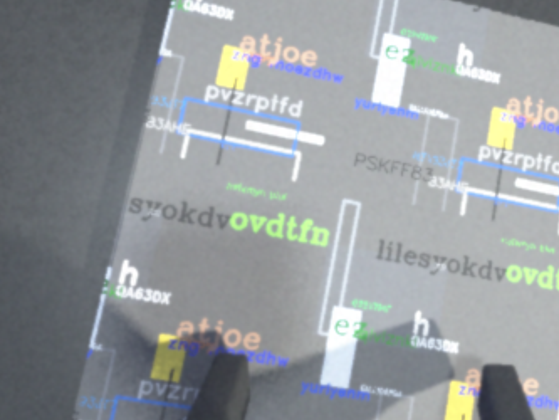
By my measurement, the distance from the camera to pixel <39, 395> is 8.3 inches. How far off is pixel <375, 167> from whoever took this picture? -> 8 inches.
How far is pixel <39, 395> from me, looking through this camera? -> 8.3 inches.
